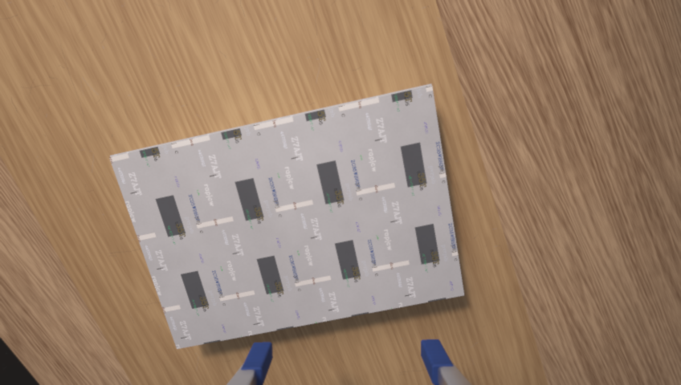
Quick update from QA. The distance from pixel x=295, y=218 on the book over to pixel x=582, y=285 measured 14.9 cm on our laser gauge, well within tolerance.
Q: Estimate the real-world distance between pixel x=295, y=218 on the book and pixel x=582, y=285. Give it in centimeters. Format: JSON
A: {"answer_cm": 14.9}
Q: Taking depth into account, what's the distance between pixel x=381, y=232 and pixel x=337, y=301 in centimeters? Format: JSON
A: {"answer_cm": 3.9}
